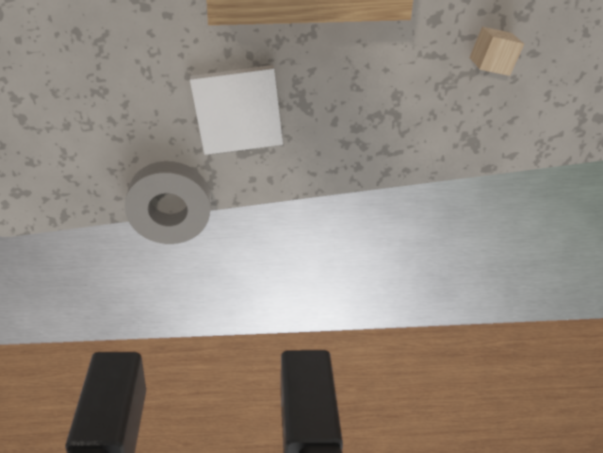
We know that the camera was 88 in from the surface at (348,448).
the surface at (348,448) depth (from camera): 88 in
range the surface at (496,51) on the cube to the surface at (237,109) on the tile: 7.4 in
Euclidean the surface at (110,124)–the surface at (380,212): 9.2 in
